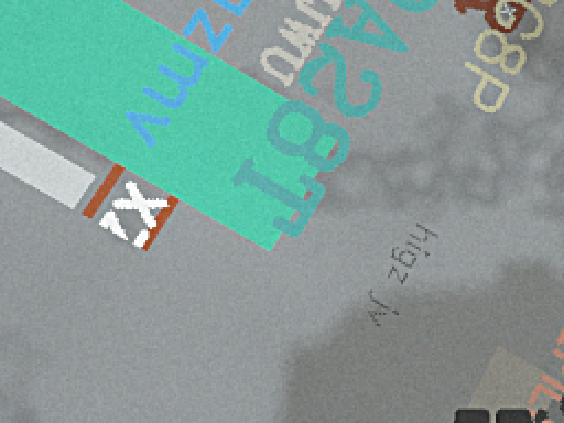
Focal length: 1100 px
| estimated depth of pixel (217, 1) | 234 millimetres. |
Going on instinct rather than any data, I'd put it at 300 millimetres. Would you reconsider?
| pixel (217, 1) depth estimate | 234 millimetres. |
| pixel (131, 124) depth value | 225 millimetres. |
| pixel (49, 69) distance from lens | 225 millimetres. |
